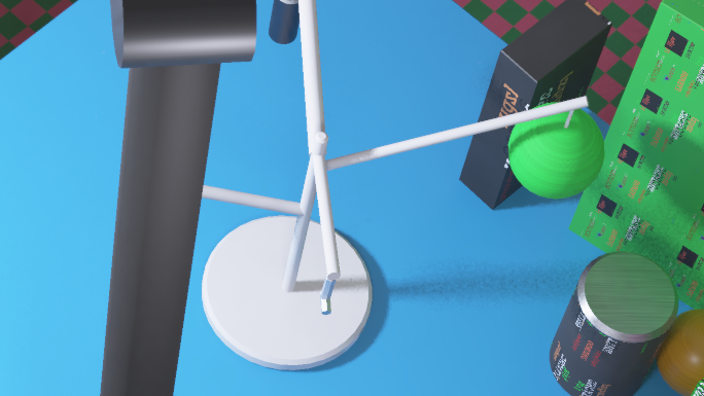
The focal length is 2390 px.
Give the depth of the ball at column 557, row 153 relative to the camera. 1.61 metres.
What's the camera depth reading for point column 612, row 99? 2.81 metres.
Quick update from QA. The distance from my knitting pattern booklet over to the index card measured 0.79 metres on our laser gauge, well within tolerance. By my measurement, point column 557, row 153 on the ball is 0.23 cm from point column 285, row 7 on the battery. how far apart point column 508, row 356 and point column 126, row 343 0.54 metres.
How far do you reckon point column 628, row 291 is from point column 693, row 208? 0.09 metres.
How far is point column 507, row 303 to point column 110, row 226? 0.3 metres.
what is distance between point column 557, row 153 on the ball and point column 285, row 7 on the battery It looks closer to 0.23 metres, so I'd double-check that 0.23 cm.
